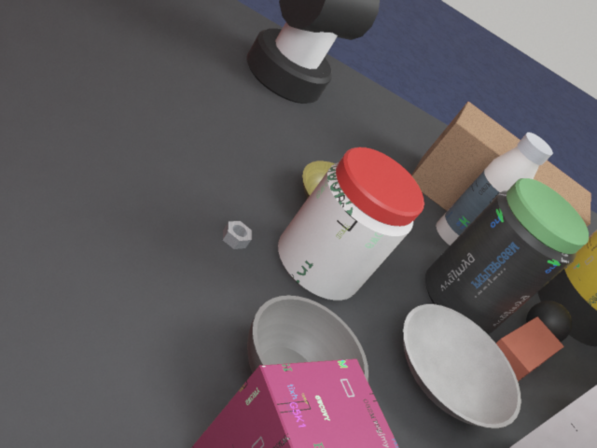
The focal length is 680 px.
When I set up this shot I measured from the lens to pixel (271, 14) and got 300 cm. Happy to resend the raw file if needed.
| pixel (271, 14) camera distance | 300 cm |
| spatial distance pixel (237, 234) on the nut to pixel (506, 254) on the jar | 21.2 cm |
